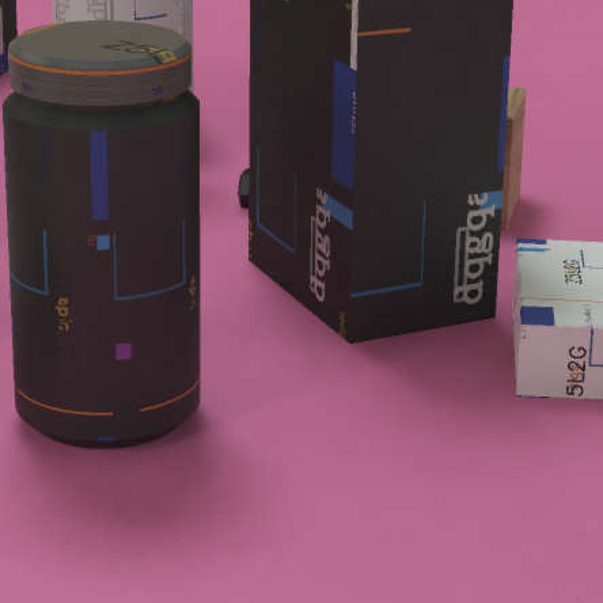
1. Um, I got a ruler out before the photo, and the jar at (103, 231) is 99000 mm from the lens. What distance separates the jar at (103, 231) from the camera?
Roughly 537 mm. The 99000 mm figure must have the wrong number or unit.
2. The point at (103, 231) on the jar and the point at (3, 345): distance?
123 mm.
